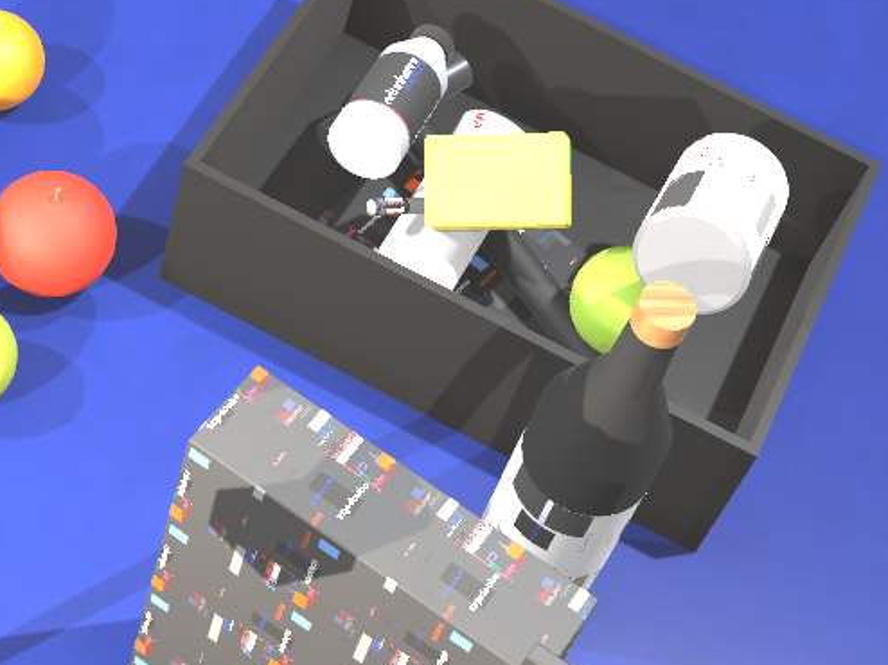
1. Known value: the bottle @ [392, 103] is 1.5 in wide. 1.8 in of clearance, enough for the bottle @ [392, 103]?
Yes.
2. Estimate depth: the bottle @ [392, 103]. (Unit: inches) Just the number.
44.5
